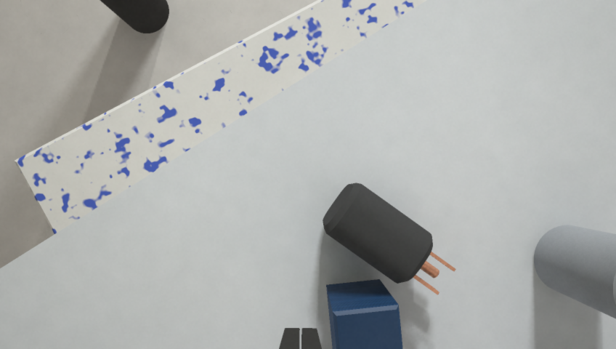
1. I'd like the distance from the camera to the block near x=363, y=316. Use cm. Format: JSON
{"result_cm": 17}
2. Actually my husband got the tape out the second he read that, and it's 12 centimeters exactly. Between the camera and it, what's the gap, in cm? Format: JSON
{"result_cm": 12}
